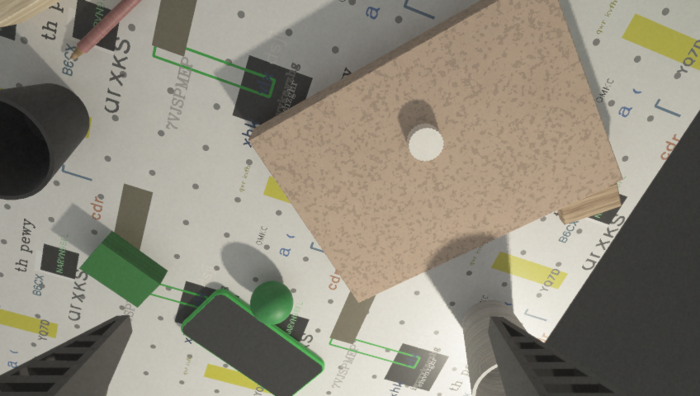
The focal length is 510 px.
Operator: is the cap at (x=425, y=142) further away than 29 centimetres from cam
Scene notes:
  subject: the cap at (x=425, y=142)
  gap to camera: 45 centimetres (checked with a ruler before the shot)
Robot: Yes
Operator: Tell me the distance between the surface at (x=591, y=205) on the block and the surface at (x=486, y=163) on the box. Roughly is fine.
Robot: 13 centimetres
